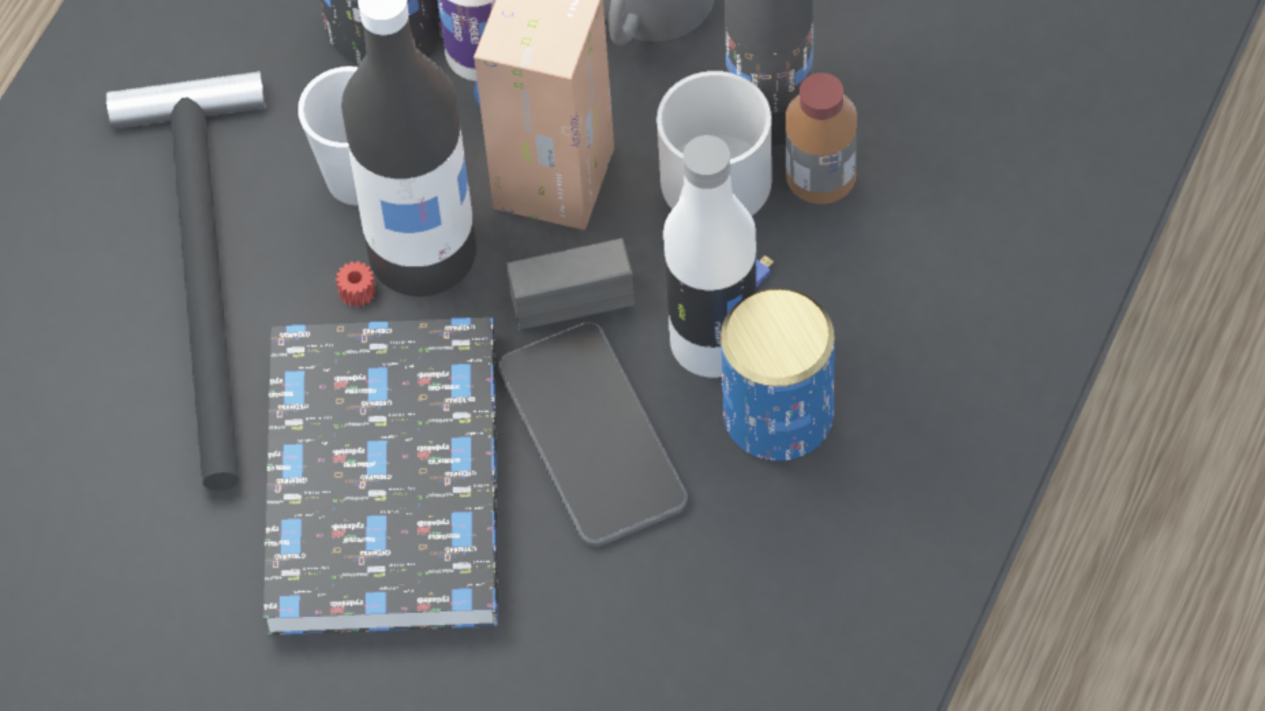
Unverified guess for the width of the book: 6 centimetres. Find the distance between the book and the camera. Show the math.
True span ≈ 15.3 cm
Endpoints: (268, 477), (496, 475)
Apparent span = √((496 − 268)² + (477 − 475)²) = 228 px
Focal length ≈ 3870 px
Depth = focal length × true span / apparent span = 3870 × 15.3 / 228 = 259.7 cm
